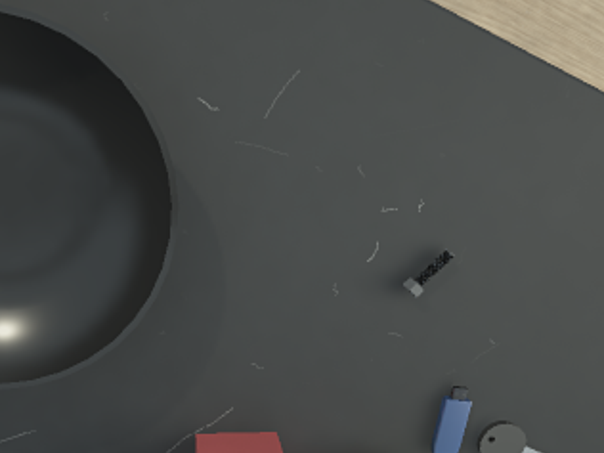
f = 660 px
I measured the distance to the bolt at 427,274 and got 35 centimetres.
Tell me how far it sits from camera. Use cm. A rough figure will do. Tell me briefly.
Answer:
Based on your figure, 35 centimetres.
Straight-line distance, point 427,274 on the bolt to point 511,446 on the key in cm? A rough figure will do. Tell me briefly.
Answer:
12 centimetres
